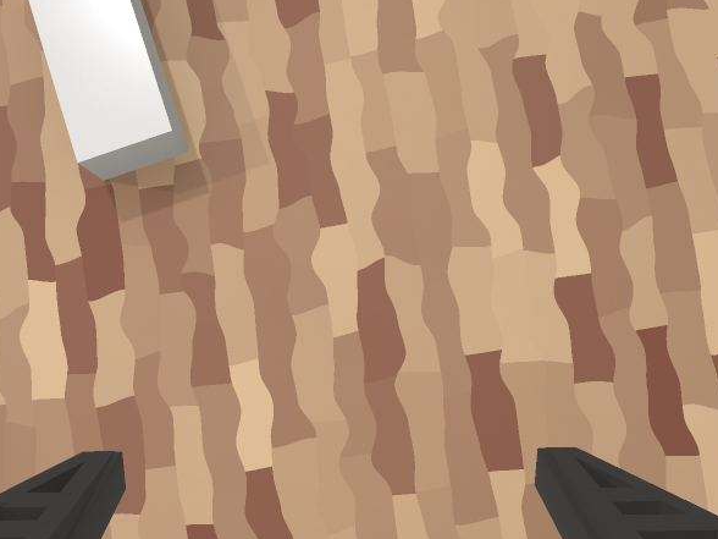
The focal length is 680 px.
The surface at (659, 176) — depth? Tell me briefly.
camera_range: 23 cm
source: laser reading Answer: It's 23 cm.
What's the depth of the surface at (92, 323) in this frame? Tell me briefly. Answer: 22.3 cm from the camera.
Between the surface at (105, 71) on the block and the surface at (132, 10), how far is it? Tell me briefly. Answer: It comes to 2.2 cm.
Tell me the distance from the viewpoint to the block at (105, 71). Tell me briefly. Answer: It's 21 cm away.
